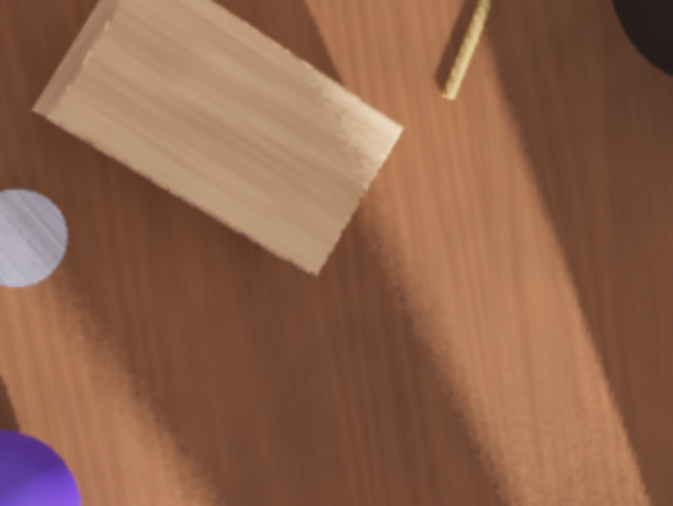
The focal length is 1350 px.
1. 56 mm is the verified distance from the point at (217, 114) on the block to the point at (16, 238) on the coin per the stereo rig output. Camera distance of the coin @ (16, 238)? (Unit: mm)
The camera is 303 mm from the coin @ (16, 238).
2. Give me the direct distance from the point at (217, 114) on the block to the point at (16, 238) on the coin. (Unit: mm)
Straight line: 56 mm.
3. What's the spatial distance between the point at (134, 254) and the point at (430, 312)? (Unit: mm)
77 mm
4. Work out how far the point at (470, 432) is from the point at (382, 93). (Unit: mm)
It comes to 91 mm.
